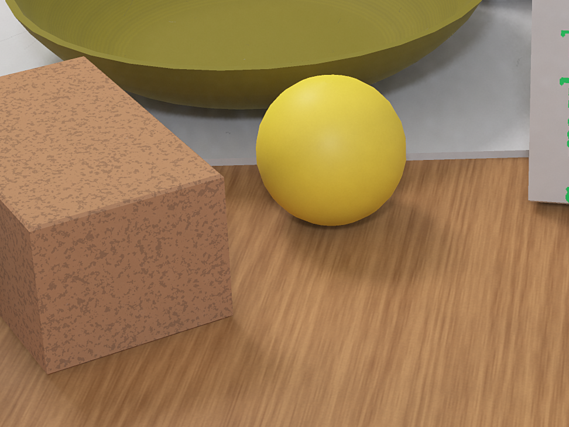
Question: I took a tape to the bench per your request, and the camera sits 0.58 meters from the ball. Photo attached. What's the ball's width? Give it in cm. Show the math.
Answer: Distance = 58.0 cm, as given
Opposite edges: (264, 116), (398, 183)
Size in the image = √((398 − 264)² + (183 − 116)²) = 150 px
Focal length ≈ 1870 px
Physical size = distance × size in the image ÷ focal length = 58.0 × 150 ÷ 1870 = 4.7 cm
